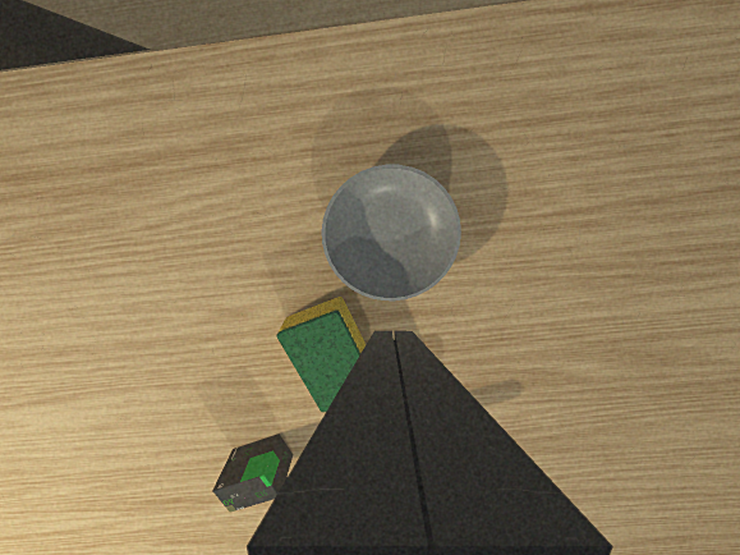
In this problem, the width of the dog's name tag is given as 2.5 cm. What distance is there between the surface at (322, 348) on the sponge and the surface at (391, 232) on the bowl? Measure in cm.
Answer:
12.6
